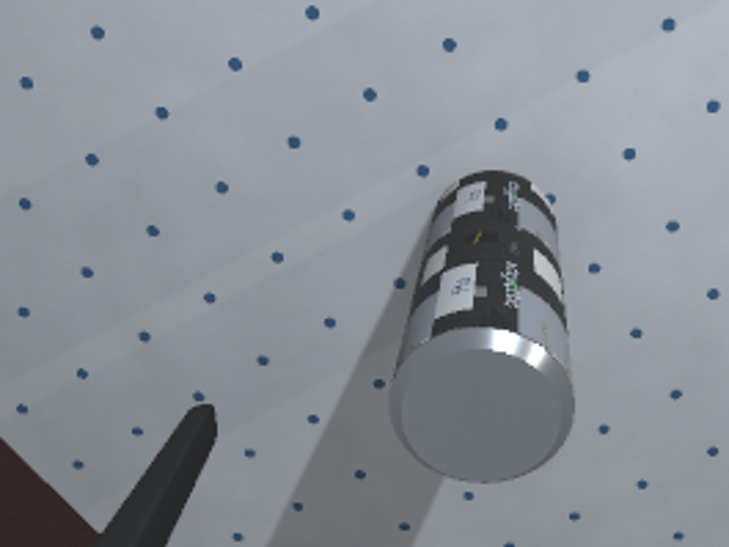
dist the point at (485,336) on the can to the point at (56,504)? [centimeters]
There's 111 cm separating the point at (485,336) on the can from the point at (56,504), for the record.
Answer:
111 centimetres
